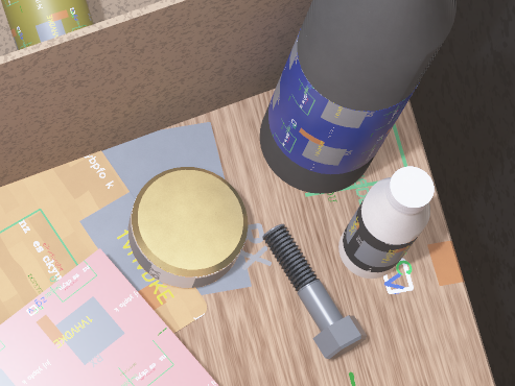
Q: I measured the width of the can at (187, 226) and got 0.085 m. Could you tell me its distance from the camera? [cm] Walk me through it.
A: Real span = 8.5 cm (your figure)
Edge pixels: (129, 227), (247, 227)
Span in the image = 247 − 129 = 118 px
Focal length ≈ 1690 px
Depth = focal length × real span ÷ span in the image = 1690 × 8.5 ÷ 118 = 121.7 cm
